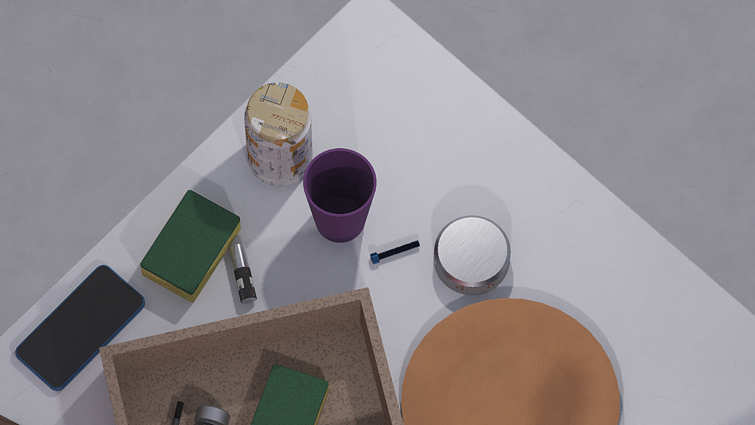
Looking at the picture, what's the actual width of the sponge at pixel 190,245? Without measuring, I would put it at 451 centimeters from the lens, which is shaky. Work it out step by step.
Depth ≈ 379.9 cm
Endpoints: (163, 228), (218, 263)
Size in the image = √((218 - 163)² + (263 - 228)²) = 65 px
Focal length ≈ 3420 px
True size = depth · size in the image / focal length = 379.9 · 65 / 3420 = 7.2 cm
